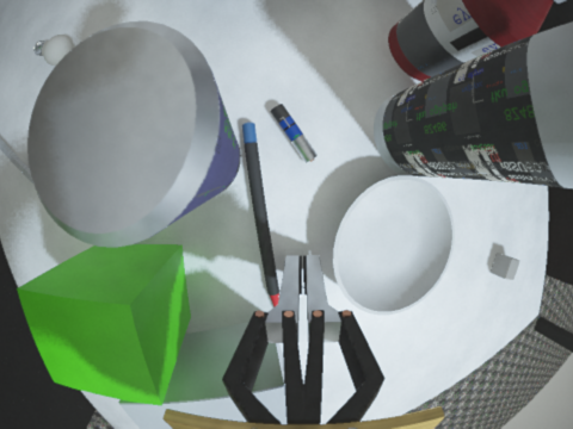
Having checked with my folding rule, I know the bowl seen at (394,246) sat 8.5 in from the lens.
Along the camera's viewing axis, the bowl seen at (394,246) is 8.5 in out.
